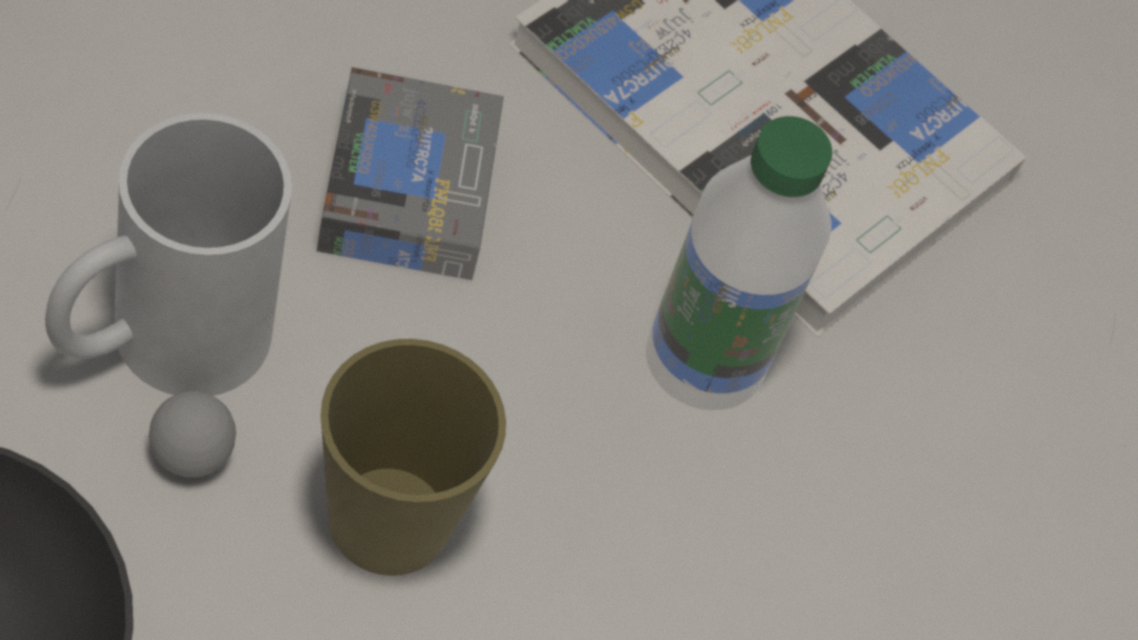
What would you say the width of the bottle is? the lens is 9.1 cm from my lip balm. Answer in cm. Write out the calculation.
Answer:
Distance from the camera ≈ 101.3 cm
Edge pixels: (687, 234), (806, 289)
Size in the image = √((806 - 687)² + (289 - 234)²) = 131 px
Focal length ≈ 2480 px
True size = distance from the camera · size in the image / focal length = 101.3 · 131 / 2480 = 5.4 cm
